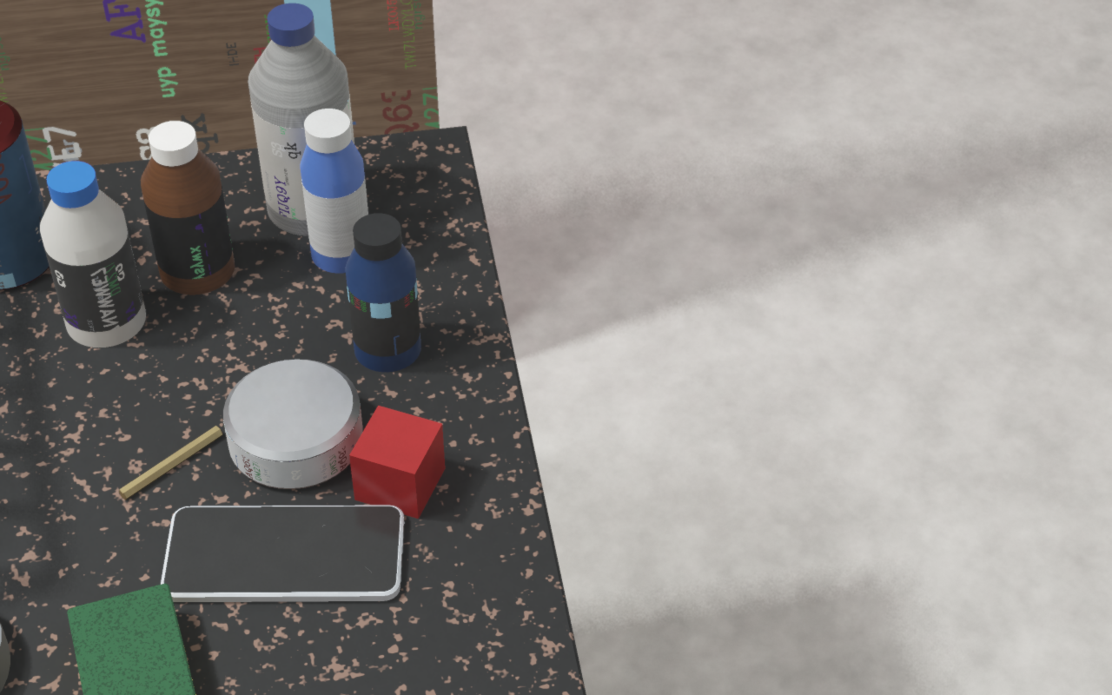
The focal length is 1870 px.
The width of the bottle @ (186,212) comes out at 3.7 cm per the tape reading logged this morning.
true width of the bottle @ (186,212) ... 3.7 cm
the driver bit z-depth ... 84.5 cm
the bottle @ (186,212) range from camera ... 88.7 cm
